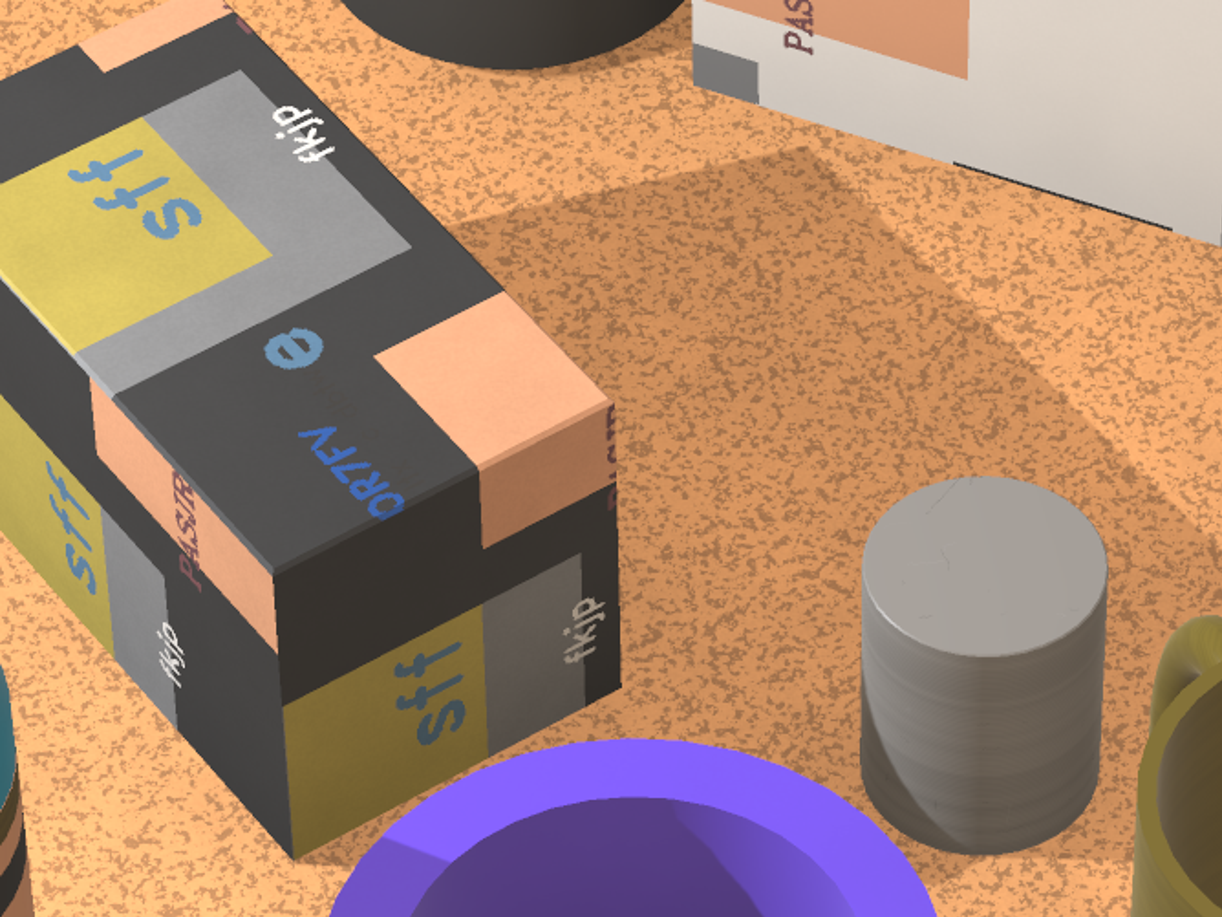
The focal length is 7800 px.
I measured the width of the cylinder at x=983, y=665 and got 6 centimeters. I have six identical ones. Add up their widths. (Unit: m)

0.36 meters.

